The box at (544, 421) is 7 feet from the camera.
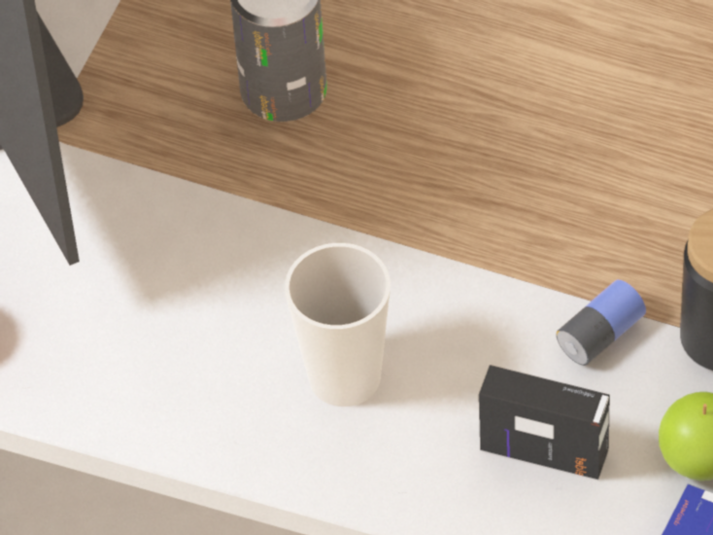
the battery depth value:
7 feet
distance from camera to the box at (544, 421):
7 feet
